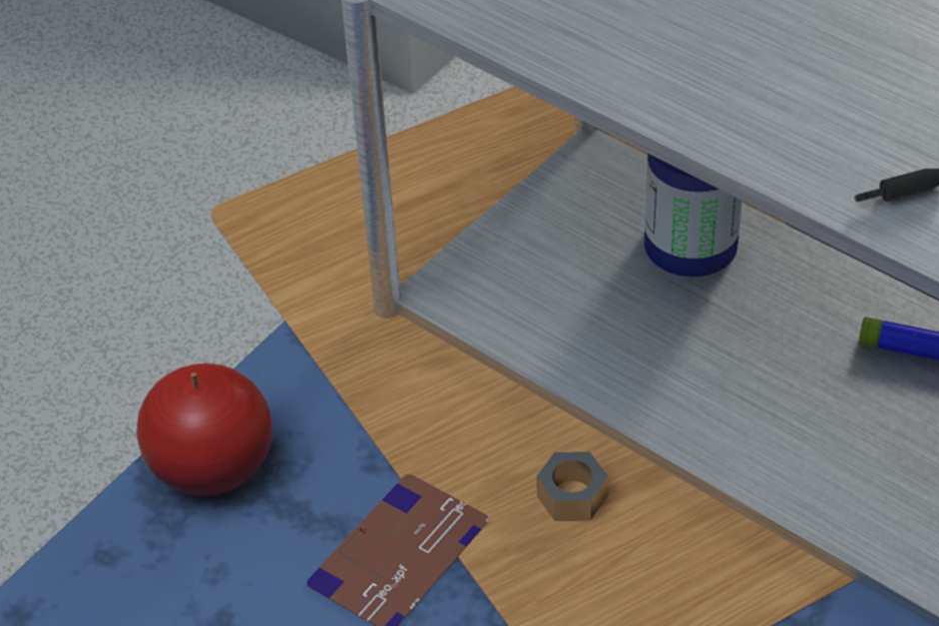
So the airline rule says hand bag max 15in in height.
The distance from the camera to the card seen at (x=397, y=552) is 38in.
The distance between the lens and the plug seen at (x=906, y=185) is 33in.
